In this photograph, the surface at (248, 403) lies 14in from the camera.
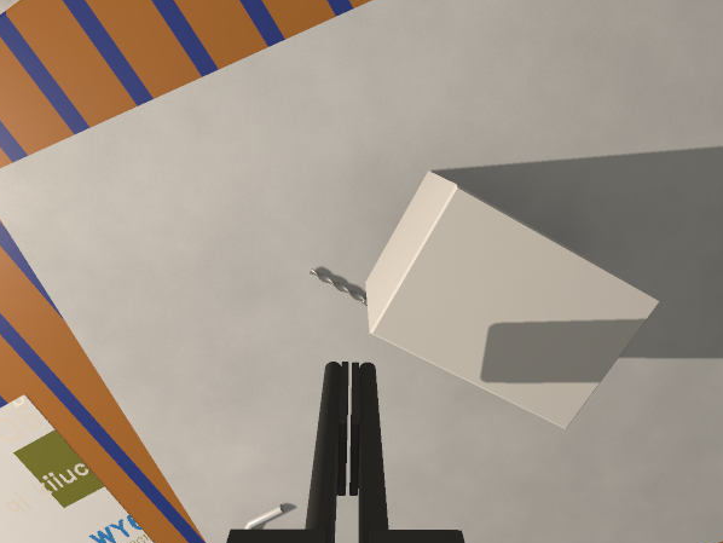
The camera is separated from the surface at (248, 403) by 14in.
